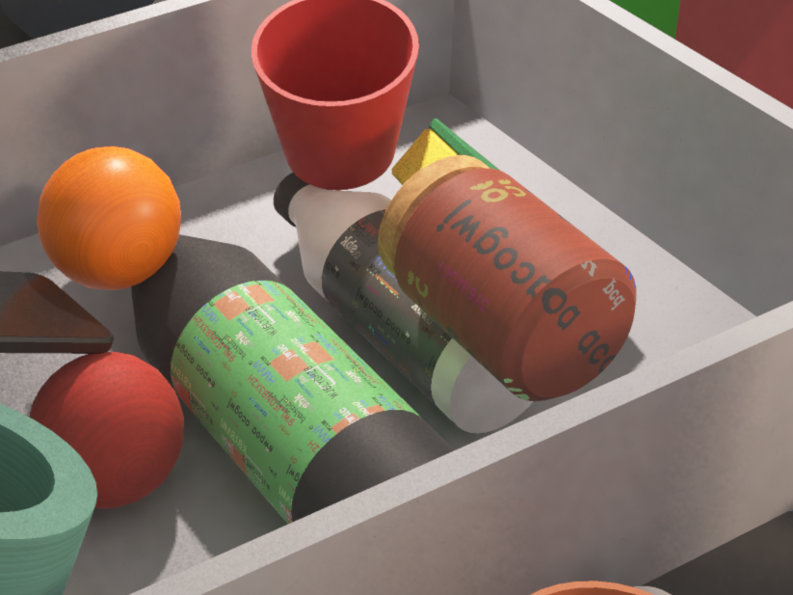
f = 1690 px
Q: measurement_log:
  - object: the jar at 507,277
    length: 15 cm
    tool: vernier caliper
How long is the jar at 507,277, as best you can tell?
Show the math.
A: Physical size = 15.0 cm (as stated)
No estimate is needed, so the answer is 15.0 cm.
